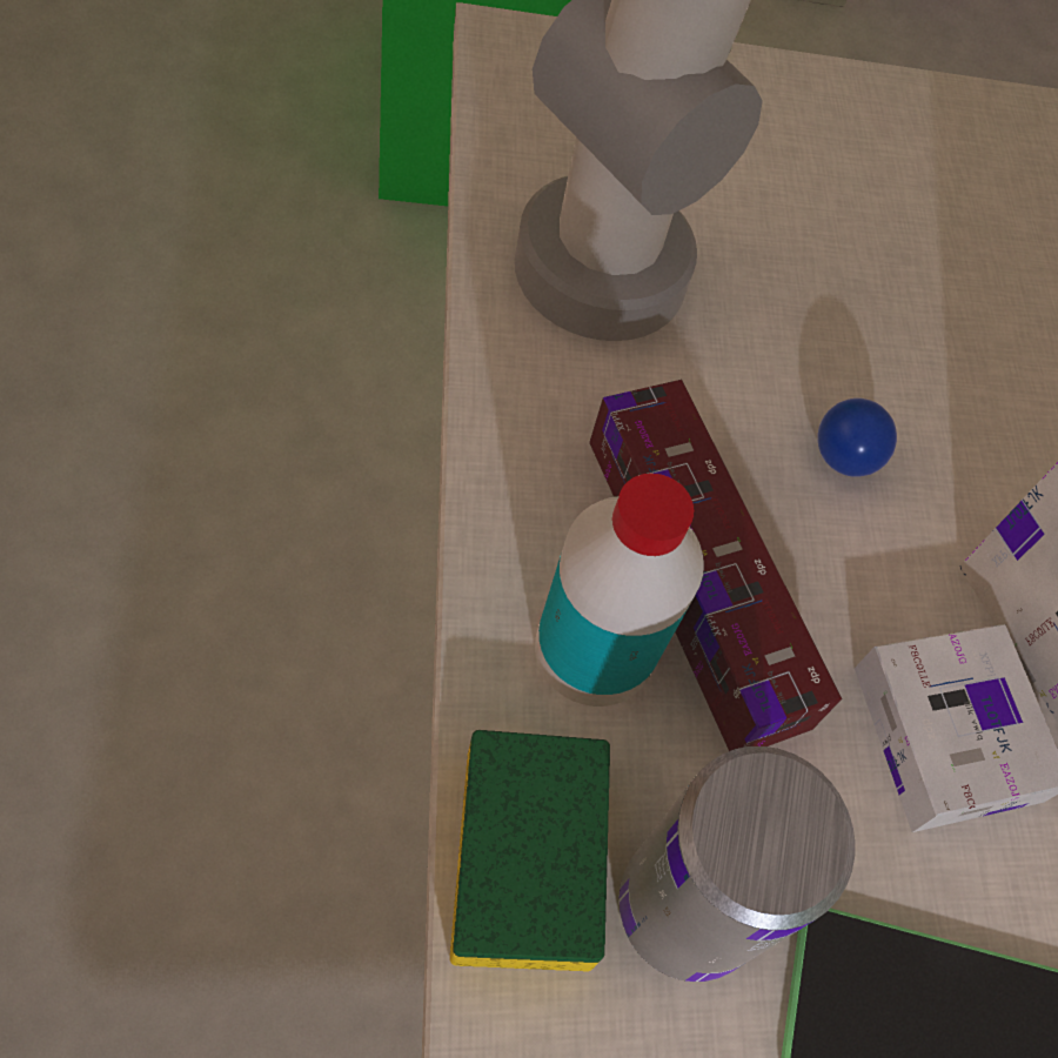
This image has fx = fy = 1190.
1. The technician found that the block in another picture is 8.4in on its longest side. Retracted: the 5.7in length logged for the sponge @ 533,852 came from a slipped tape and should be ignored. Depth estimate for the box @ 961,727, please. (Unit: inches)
22.3in
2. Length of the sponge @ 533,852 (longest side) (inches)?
3.8in
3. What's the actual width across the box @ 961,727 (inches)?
3.1in
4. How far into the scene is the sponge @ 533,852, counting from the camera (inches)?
19.5in
